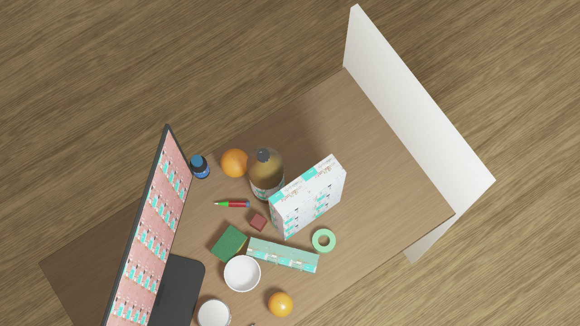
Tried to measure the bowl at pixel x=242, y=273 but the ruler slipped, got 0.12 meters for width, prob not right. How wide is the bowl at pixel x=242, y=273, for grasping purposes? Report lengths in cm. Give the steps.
Depth ≈ 193.1 cm
Edge pixels: (224, 273), (260, 273)
Apparent span = 260 - 224 = 36 px
Focal length ≈ 750 px
Physical span = depth * apparent span / focal length = 193.1 * 36 / 750 = 9.3 cm
